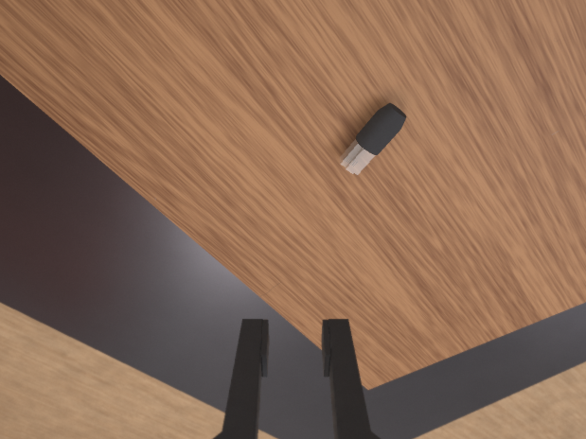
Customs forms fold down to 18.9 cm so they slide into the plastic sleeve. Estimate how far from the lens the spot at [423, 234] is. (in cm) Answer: Roughly 27.4 cm
